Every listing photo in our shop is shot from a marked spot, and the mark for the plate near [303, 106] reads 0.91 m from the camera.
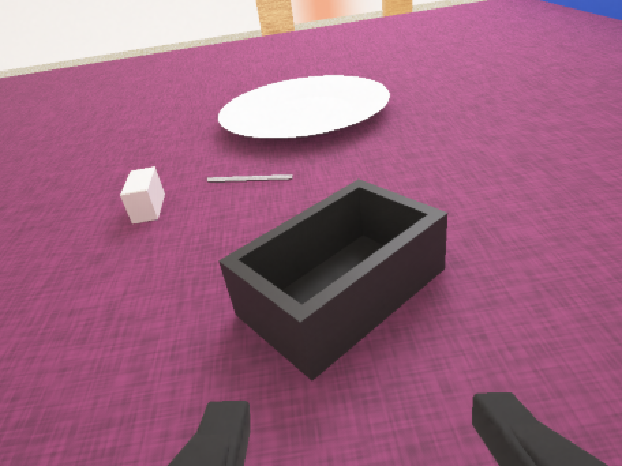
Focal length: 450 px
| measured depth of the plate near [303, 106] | 0.91 m |
